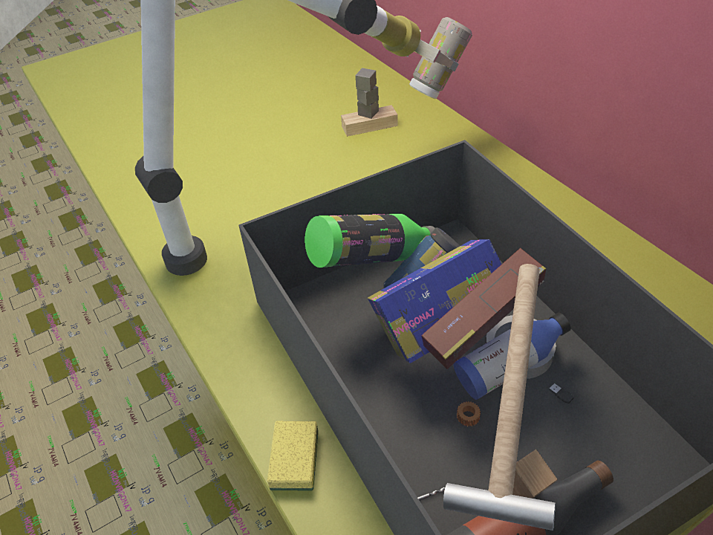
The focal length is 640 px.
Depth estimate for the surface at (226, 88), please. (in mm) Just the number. 1552
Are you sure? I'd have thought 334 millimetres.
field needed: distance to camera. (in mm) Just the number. 1552
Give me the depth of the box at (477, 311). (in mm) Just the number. 809
